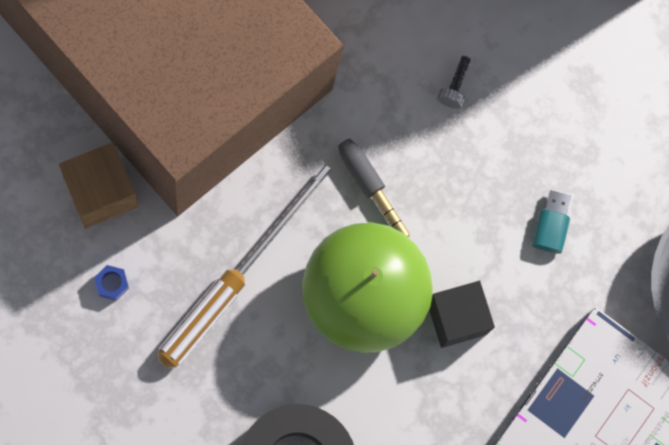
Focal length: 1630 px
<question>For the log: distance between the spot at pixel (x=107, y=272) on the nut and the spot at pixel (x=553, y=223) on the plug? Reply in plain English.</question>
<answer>~0.239 m</answer>
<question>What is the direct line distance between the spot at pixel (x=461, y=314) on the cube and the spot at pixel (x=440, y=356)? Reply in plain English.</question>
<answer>Close to 0.033 m.</answer>
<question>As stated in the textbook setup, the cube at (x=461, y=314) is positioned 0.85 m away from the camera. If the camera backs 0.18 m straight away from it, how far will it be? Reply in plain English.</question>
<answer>That would be 1.03 m.</answer>
